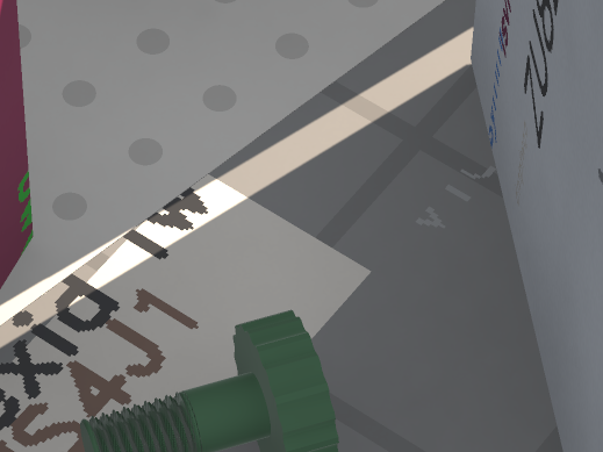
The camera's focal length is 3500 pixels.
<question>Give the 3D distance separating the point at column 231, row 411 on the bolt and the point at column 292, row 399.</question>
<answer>approx. 10 mm</answer>
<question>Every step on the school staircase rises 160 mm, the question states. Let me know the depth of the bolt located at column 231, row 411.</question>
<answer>approx. 498 mm</answer>
